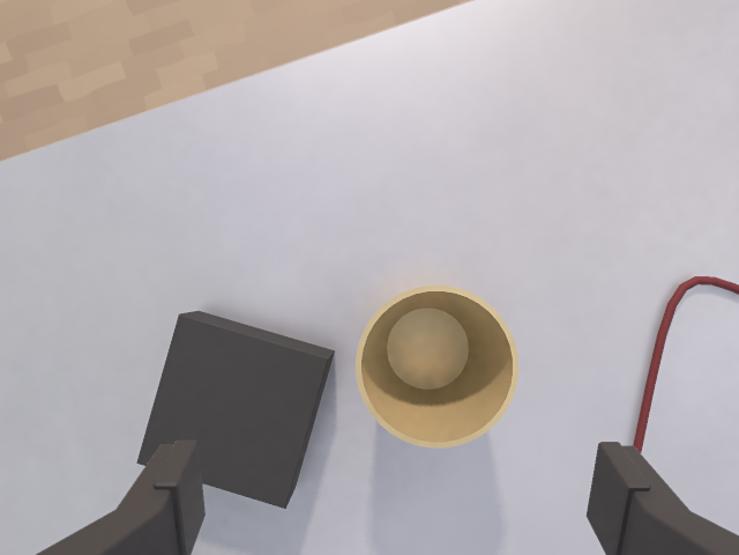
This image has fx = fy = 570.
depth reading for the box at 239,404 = 34.1 centimetres
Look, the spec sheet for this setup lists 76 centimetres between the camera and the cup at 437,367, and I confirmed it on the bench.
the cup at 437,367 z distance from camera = 76 centimetres
